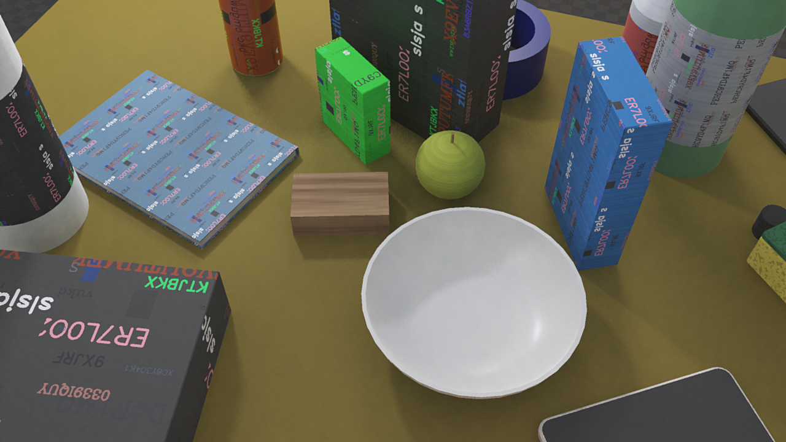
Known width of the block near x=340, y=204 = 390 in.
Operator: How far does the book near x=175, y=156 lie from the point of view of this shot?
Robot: around 27.5 in
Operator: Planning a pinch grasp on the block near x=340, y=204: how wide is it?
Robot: I think there's been a mix-up: it looks like 2.1 in, not 390 in.
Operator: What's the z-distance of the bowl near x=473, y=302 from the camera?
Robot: around 24 in
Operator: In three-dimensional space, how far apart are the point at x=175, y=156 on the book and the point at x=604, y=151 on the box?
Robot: around 14.9 in
